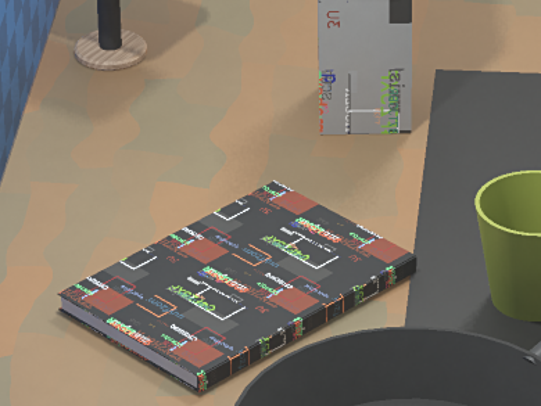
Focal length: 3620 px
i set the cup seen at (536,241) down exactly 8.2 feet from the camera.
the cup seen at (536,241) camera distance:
8.2 feet
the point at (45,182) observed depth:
8.9 feet
